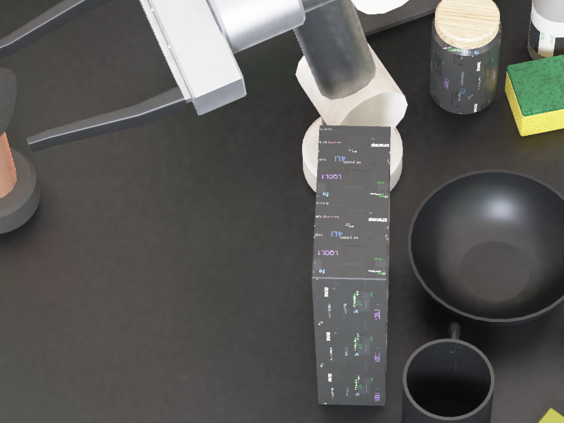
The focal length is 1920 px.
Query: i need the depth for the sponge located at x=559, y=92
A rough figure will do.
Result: around 1.8 metres
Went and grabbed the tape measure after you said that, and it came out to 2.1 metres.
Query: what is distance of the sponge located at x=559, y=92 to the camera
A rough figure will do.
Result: 2.1 metres
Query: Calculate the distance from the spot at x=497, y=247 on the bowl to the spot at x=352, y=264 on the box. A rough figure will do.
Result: around 0.3 metres
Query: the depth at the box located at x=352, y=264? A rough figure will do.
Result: around 1.8 metres
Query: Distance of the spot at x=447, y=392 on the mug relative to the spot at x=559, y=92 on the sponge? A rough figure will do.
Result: around 0.4 metres
